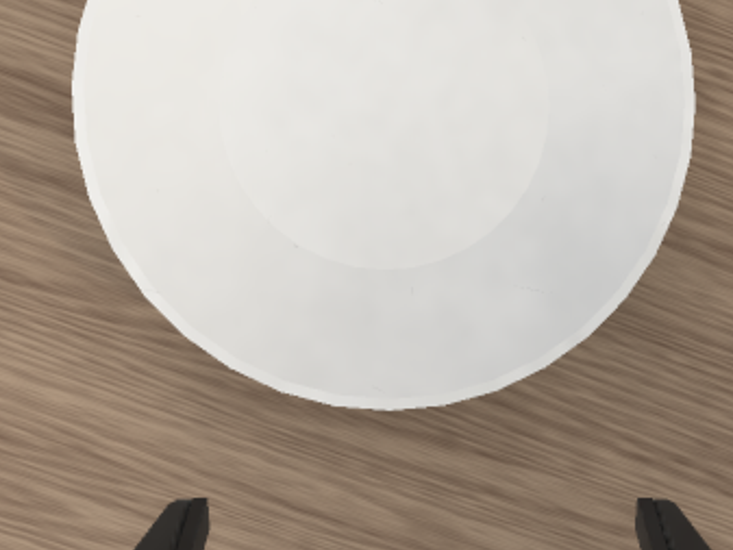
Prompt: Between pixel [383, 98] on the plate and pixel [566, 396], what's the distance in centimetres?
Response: 10.2 cm

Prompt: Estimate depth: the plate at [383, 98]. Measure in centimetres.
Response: 33 cm

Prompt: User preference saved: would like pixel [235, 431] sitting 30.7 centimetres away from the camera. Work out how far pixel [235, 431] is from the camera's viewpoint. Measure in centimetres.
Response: 33.4 cm

